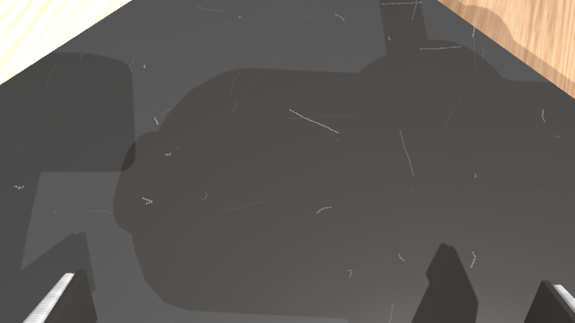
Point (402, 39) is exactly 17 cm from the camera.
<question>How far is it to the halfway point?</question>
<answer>8.5 cm</answer>
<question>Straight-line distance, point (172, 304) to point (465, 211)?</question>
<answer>10.2 cm</answer>
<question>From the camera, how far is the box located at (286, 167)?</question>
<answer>14.8 cm</answer>
